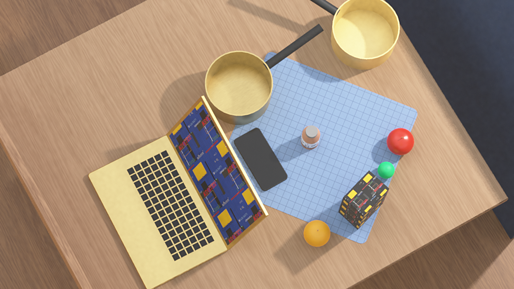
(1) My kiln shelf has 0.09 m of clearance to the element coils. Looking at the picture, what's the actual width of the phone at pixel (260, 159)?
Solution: 0.07 m
